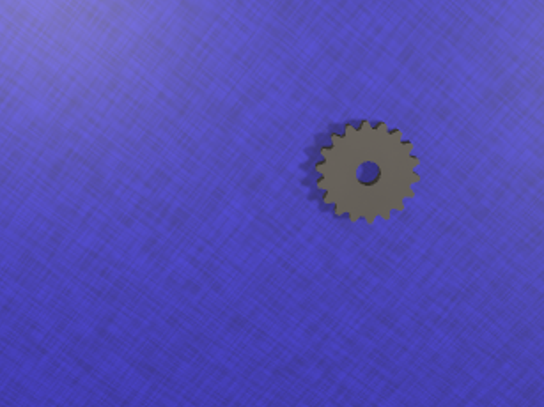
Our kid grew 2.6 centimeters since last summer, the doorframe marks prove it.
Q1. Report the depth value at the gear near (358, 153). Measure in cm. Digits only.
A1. 36

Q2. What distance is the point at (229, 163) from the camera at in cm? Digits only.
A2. 38

